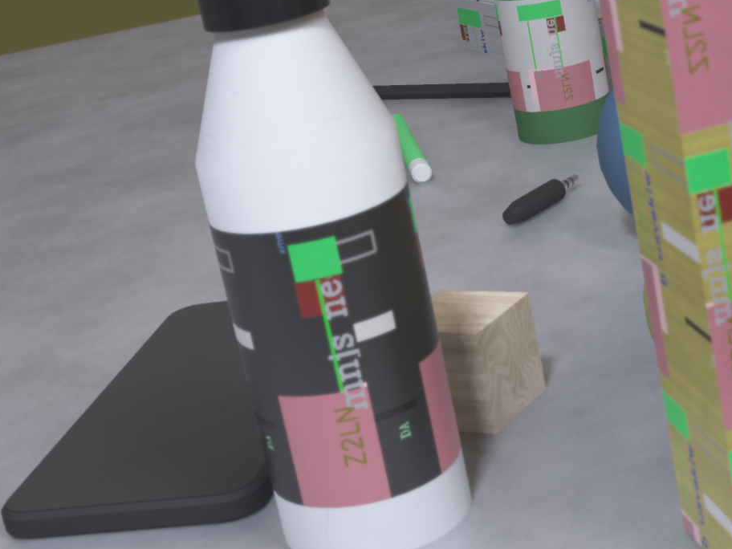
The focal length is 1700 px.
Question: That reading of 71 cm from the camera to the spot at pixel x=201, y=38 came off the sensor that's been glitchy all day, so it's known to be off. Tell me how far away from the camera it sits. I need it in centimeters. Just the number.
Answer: 120.7

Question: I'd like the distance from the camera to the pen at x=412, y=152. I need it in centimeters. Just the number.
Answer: 74.5

